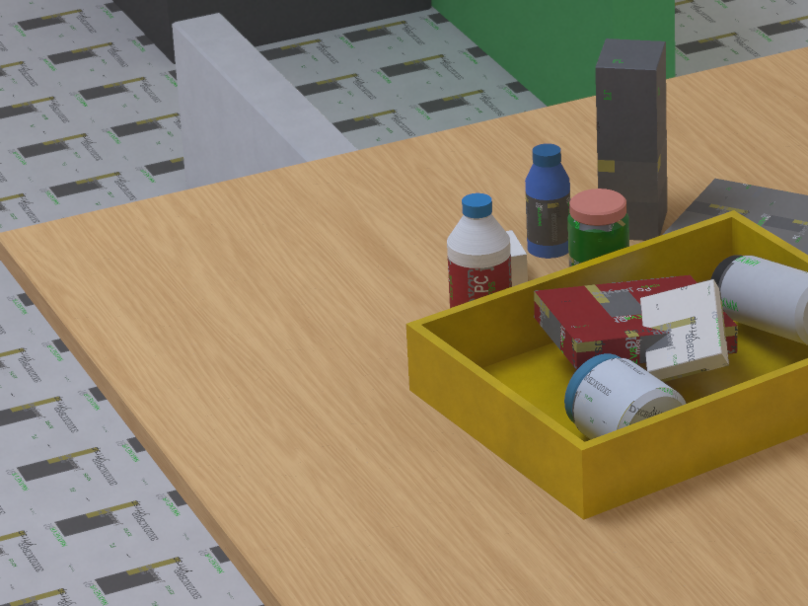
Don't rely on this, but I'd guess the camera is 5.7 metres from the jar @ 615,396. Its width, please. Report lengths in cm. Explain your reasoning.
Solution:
Distance from the camera ~ 334.5 cm
Edges: (565, 408), (652, 375)
Apparent size = sqrt((652 - 565)**2 + (408 - 375)**2) = 93 px
Focal length ~ 3550 px
Actual size = distance from the camera * apparent size / focal length = 334.5 * 93 / 3550 = 8.8 cm
